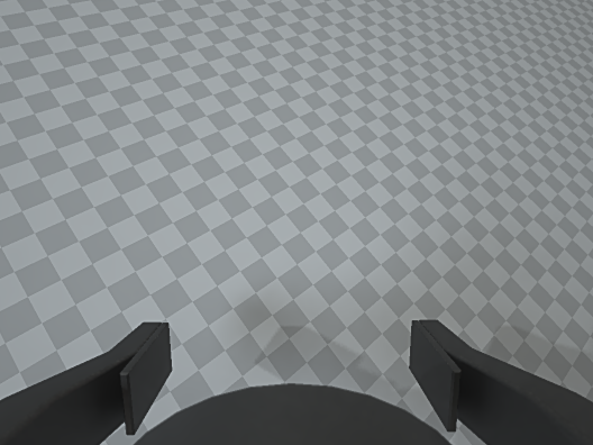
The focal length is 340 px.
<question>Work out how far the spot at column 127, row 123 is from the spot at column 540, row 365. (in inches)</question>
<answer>Looks like 10.7 inches.</answer>
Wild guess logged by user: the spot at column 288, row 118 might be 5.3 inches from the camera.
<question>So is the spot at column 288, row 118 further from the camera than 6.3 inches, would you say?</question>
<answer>Yes.</answer>
